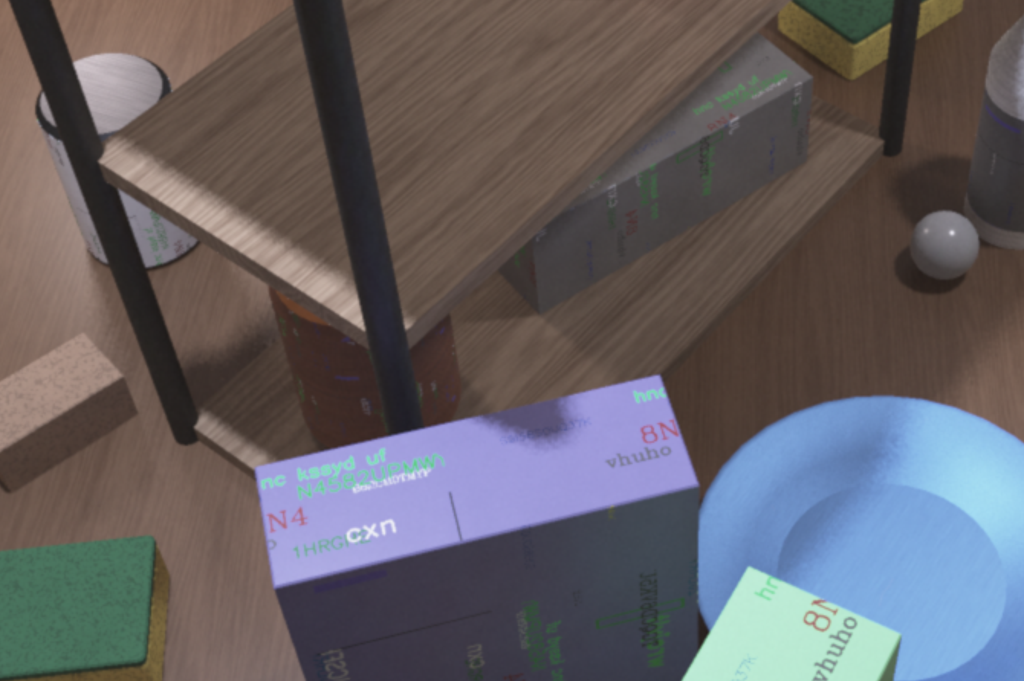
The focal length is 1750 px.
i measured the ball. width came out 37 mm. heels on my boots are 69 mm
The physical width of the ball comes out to 37 mm.
